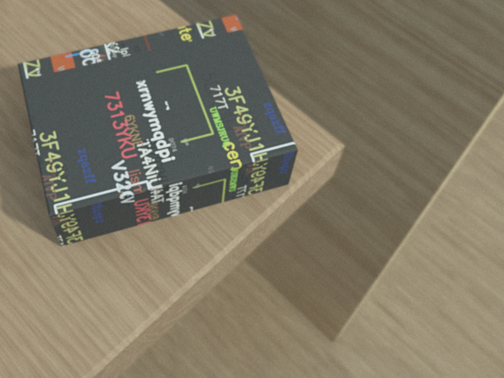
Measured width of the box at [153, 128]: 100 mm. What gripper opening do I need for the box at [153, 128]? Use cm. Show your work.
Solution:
Physical size = 10.0 cm (your figure)
So the width is 10.0 cm.
